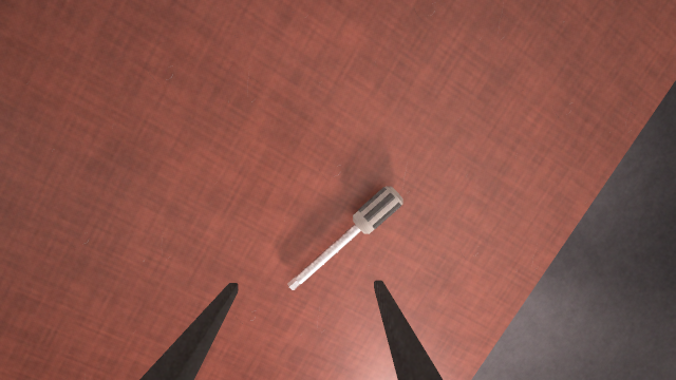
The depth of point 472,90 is 26 cm.
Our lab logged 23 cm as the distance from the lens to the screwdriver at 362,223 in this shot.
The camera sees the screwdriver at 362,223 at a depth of 23 cm.
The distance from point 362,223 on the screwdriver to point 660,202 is 152 cm.
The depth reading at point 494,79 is 24 cm.
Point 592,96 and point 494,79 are 9 cm apart.
